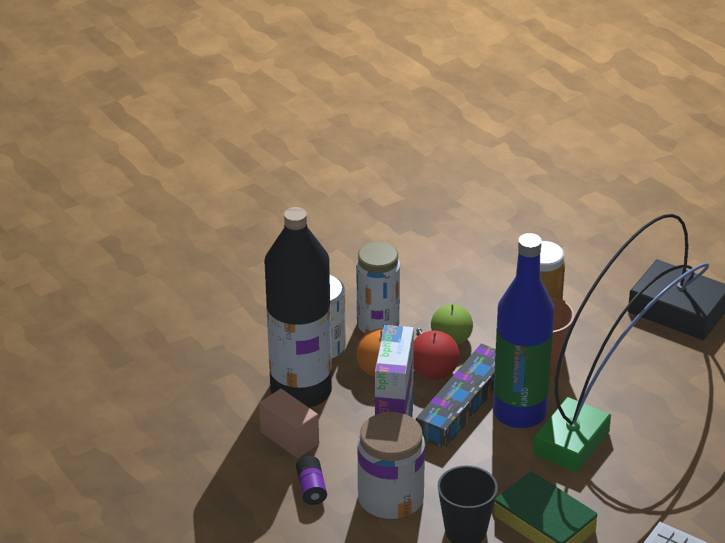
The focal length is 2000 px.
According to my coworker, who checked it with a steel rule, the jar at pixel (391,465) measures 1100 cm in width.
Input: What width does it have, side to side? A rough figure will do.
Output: Roughly 9 cm. The 1100 cm figure must have the wrong number or unit.
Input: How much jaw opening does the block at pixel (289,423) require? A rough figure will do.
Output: 7 cm
